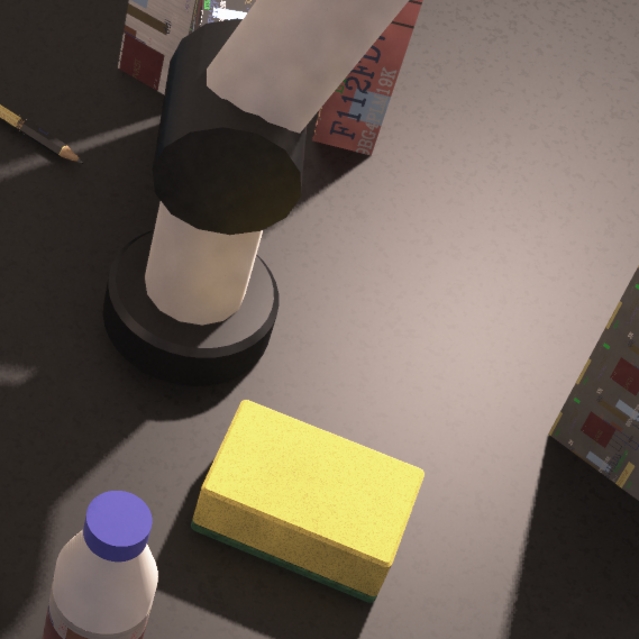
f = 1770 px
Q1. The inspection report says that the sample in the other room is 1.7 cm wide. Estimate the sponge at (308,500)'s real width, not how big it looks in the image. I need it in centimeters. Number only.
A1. 10.8

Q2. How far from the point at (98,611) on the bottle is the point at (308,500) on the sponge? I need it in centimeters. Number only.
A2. 18.3

